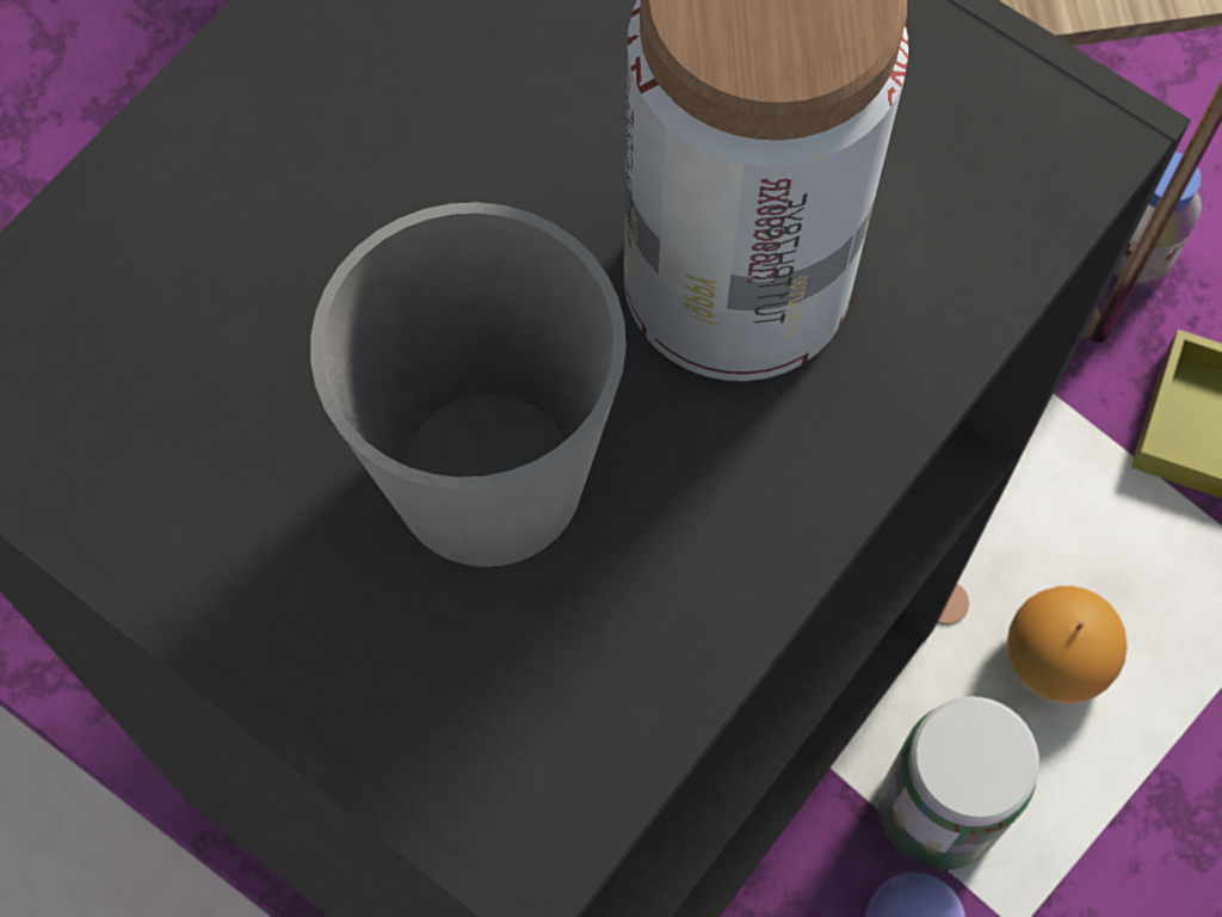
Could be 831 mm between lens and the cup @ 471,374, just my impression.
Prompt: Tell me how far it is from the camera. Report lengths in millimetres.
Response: It's 576 mm away.

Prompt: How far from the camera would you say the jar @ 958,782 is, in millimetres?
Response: 968 mm.

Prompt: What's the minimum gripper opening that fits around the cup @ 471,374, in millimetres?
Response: Around 75 mm, I'd say.

